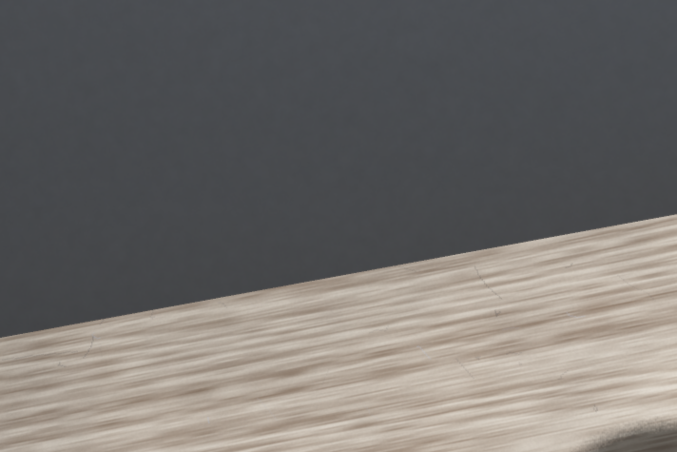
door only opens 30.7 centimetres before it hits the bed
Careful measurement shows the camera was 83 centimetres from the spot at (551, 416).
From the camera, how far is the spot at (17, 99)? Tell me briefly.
That's 74.5 centimetres.

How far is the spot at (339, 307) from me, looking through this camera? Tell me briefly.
87 centimetres from the camera.

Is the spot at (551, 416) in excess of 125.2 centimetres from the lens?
no

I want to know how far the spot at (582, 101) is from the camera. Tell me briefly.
That's 79.3 centimetres.

